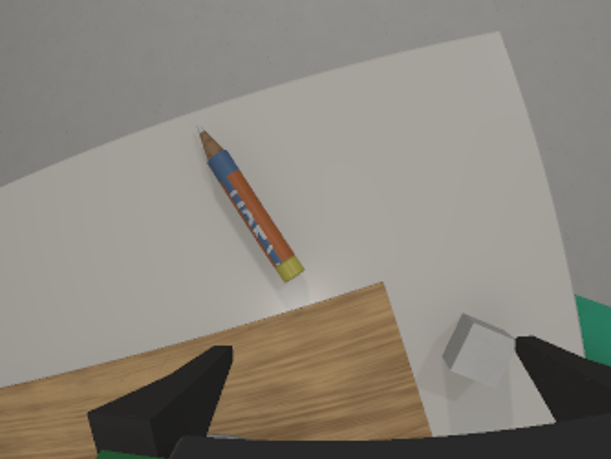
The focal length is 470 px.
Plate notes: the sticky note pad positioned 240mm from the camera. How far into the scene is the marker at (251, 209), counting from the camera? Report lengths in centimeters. 29.4
